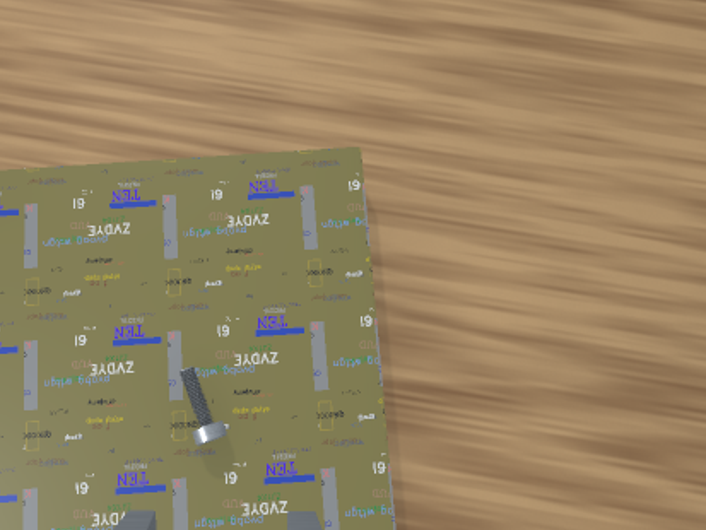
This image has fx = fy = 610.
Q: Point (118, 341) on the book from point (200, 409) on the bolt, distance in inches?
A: About 1.7 inches apart.
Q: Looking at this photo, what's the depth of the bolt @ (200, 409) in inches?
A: 8.2 inches or so.
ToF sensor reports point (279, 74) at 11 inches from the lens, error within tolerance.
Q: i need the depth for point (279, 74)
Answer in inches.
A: Using the given value, 11 inches.
